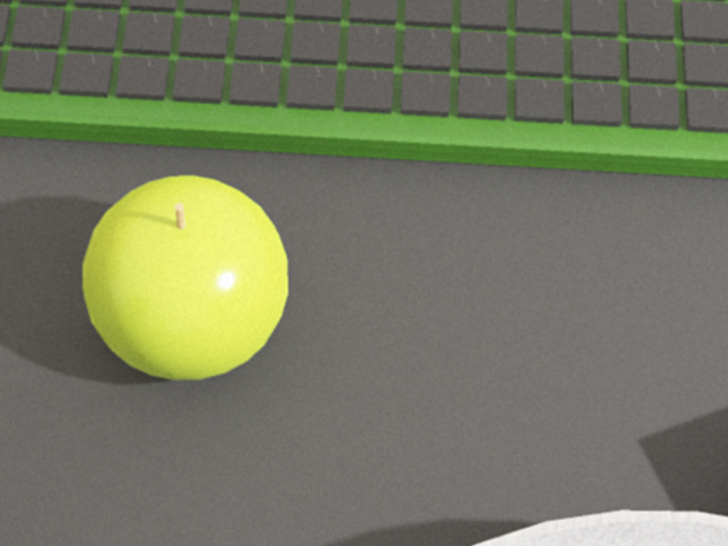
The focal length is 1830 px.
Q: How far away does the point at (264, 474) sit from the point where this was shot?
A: 55.5 cm.
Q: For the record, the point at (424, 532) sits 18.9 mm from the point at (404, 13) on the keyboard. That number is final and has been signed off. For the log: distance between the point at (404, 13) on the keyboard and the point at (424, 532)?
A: About 18.9 cm, going by the photo. Is 18.9 mm a typo?
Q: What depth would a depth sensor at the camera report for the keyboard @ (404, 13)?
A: 63.5 cm.
